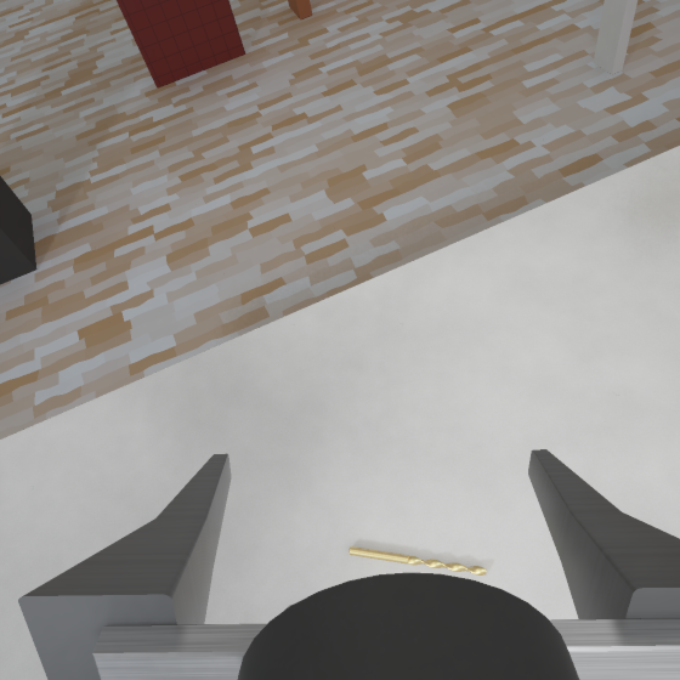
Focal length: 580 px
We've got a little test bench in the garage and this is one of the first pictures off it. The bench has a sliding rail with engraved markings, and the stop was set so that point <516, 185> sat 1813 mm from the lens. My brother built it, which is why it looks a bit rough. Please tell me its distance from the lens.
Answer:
1813 mm
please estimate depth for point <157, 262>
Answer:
1900 mm
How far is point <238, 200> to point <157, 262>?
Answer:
354 mm
